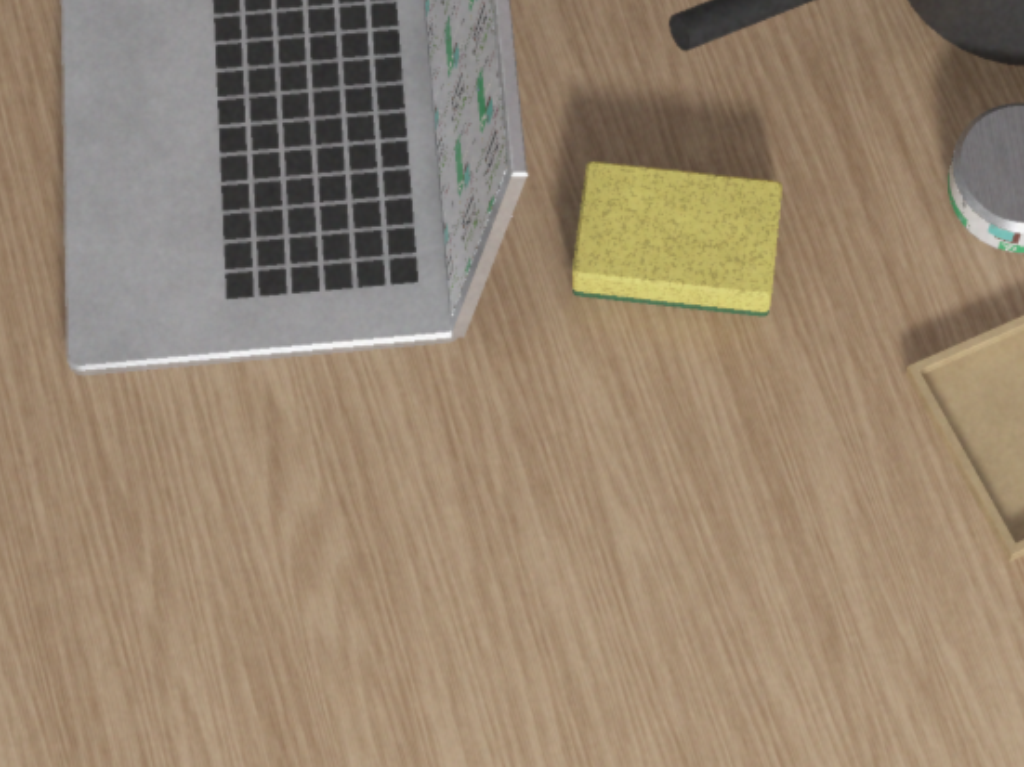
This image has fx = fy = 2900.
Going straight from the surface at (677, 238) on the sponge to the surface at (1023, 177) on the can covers 20cm.
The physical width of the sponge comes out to 8cm.
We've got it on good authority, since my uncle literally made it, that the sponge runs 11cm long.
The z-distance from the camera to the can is 161cm.
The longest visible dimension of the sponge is 11cm.
